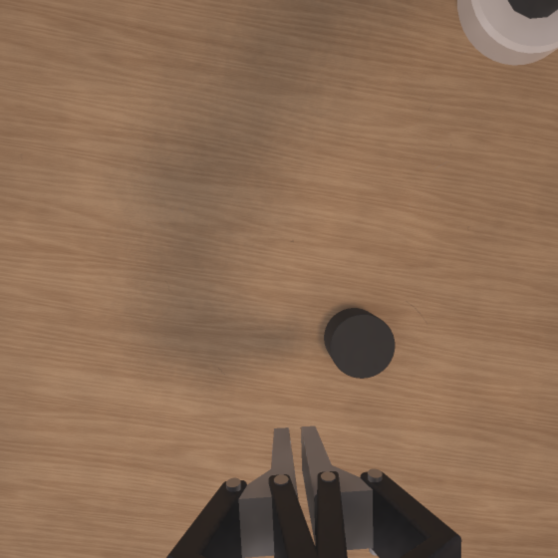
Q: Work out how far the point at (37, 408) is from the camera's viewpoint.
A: 28.7 cm
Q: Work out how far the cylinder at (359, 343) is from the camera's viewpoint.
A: 26.2 cm
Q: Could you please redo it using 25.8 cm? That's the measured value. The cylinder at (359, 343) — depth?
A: 25.8 cm
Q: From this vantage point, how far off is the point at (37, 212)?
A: 27.2 cm
